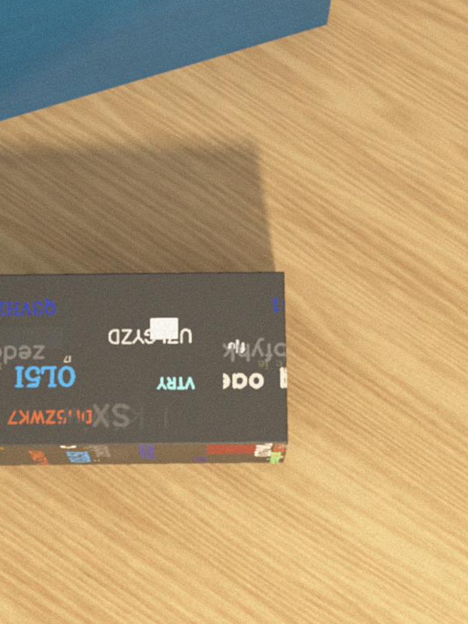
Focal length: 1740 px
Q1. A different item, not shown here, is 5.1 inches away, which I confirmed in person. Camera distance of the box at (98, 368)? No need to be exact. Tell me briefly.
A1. The camera is 30 inches from the box at (98, 368).

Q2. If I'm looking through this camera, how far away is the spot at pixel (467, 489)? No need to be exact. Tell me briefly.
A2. Maybe 32 inches.

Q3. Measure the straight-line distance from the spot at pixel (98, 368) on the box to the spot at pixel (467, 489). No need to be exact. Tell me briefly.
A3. Approximately 7 inches.

